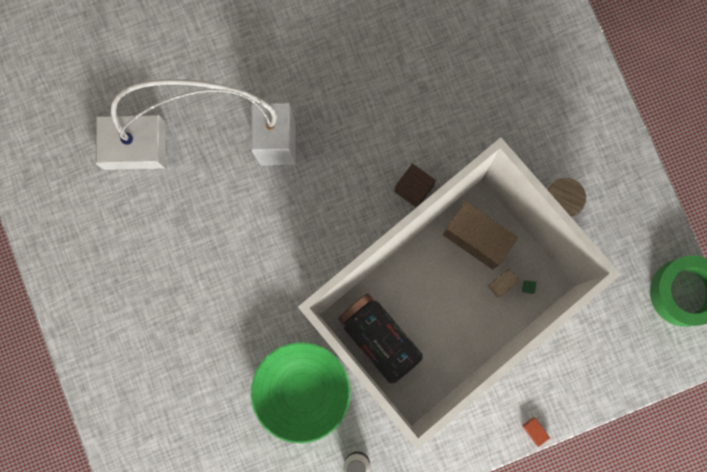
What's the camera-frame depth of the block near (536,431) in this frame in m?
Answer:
about 1.37 m
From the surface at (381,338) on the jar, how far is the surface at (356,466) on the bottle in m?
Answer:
about 0.2 m
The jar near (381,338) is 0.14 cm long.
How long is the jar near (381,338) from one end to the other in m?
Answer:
0.14 cm can't be right. It looks like about 0.14 m.
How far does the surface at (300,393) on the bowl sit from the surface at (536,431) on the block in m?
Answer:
about 0.39 m
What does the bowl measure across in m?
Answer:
about 0.16 m
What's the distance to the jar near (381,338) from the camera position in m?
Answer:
about 1.33 m
